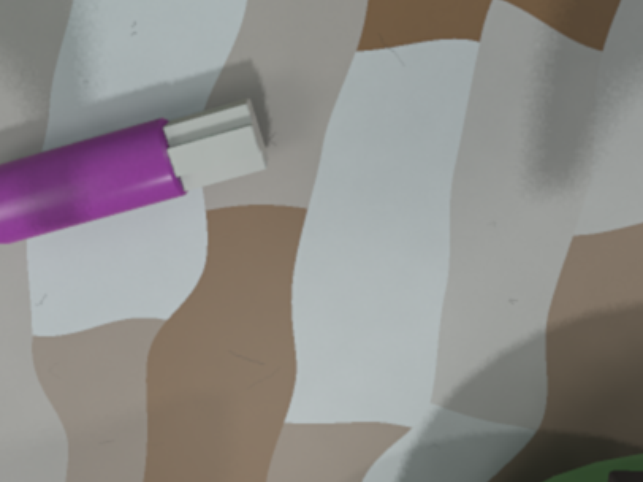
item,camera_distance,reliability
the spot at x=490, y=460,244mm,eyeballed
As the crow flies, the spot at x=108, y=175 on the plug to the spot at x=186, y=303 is 33mm.
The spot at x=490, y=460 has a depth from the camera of 152mm.
